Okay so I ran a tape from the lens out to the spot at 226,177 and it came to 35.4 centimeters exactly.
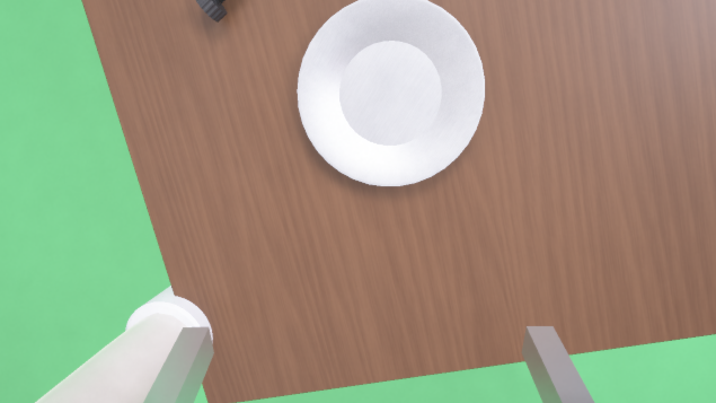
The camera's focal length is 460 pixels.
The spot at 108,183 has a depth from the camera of 92.6 centimeters.
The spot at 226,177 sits 35.4 centimeters from the camera.
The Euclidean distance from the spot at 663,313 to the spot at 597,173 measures 11.4 centimeters.
